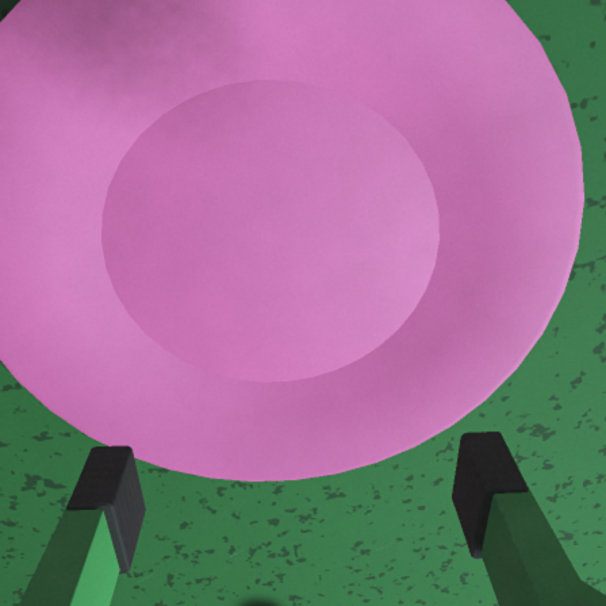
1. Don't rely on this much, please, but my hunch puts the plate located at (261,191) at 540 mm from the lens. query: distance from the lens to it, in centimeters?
23.1 centimetres.
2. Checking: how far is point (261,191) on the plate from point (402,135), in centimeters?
6.4 centimetres.
